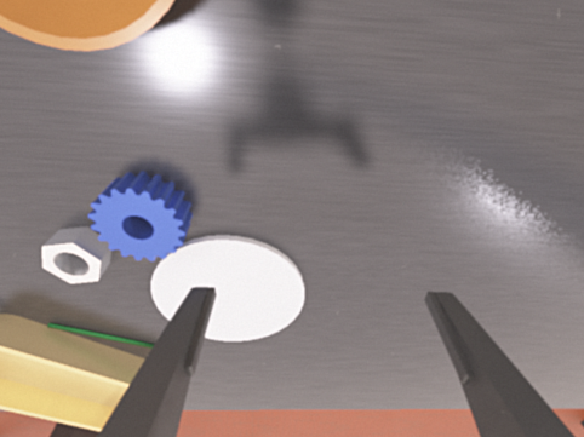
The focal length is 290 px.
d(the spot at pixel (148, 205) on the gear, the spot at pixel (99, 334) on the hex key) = 13.2 cm
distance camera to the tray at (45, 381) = 22.9 cm
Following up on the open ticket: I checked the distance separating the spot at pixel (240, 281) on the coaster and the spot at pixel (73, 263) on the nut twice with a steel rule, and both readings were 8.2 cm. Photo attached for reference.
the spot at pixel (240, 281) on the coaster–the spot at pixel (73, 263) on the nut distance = 8.2 cm
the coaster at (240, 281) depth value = 15.8 cm
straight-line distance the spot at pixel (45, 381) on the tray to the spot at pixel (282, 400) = 17.9 cm
